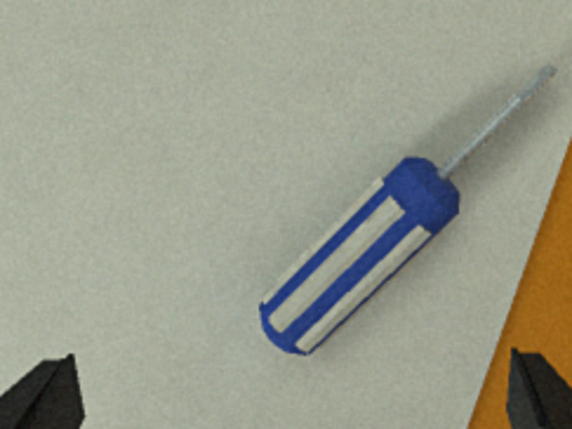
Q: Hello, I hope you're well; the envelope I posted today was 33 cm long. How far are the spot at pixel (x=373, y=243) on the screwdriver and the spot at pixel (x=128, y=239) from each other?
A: approx 6.3 cm
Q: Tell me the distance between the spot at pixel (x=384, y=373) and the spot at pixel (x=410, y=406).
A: Straight line: 1.4 cm.
